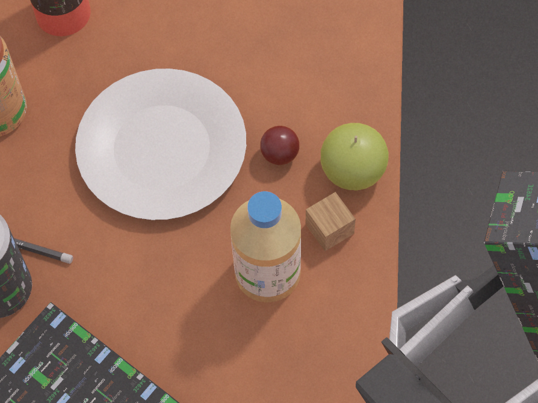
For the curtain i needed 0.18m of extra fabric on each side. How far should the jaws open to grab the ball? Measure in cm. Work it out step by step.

Depth ≈ 132.7 cm
Edges: (260, 145), (299, 145)
Size in the image = 299 - 260 = 39 px
Focal length ≈ 1330 px
Physical size = depth × size in the image / focal length = 132.7 × 39 / 1330 = 3.9 cm
